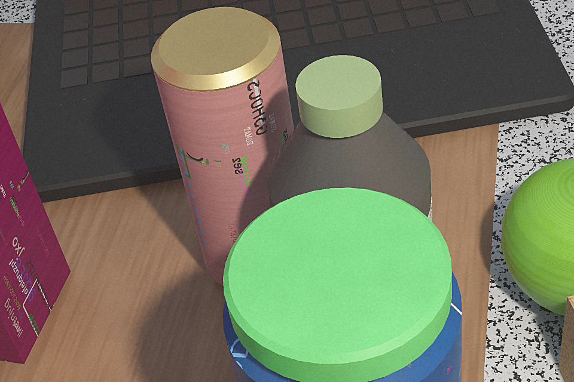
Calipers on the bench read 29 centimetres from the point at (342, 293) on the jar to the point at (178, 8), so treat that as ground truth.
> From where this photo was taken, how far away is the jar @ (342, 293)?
23.1 centimetres
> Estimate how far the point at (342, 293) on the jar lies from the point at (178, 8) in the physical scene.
29 centimetres
